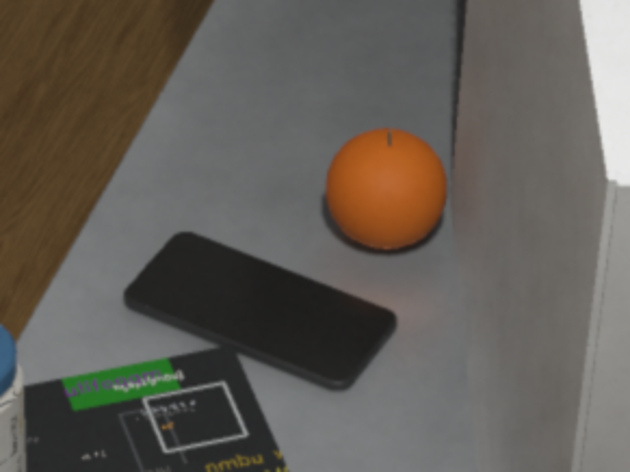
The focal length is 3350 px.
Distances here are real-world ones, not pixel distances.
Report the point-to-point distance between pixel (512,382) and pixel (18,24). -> 1.94 metres.
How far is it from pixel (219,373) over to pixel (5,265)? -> 1.41 metres.
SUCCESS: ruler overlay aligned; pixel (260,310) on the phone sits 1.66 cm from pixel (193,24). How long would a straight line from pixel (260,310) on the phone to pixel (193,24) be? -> I think there's been a mix-up: it looks like 1.66 metres, not 1.66 cm.
